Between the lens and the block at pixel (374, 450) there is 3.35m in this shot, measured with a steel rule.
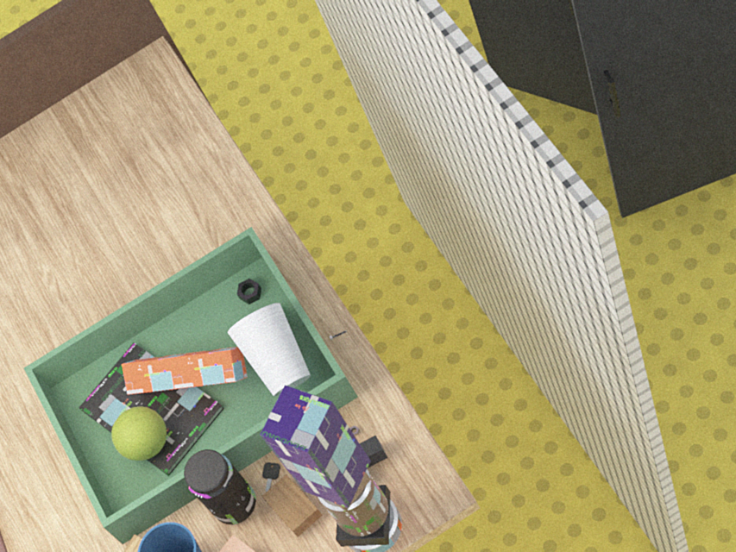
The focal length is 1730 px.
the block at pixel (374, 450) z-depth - 3.35m.
